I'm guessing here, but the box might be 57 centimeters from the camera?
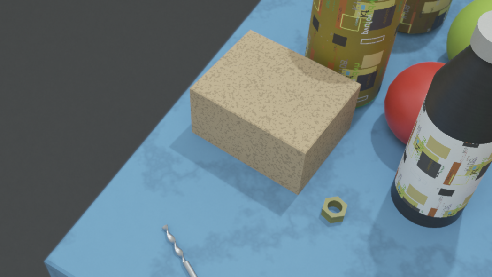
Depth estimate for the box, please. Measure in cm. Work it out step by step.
Physical size ≈ 11.2 cm
Edge pixels: (210, 68), (337, 144)
Apparent size = √((337 - 210)² + (144 - 68)²) = 148 px
Focal length ≈ 630 px
Depth = focal length · physical size / apparent size = 630 · 11.2 / 148 = 47.7 cm
